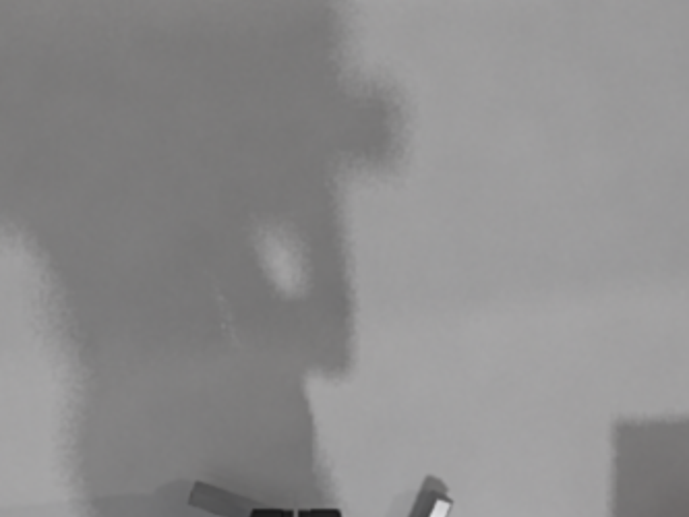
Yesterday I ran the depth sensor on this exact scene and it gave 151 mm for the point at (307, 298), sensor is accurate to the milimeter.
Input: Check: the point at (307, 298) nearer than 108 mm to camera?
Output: No.
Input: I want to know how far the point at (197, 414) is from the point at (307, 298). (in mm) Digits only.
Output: 37
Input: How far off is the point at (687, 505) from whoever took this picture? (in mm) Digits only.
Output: 160
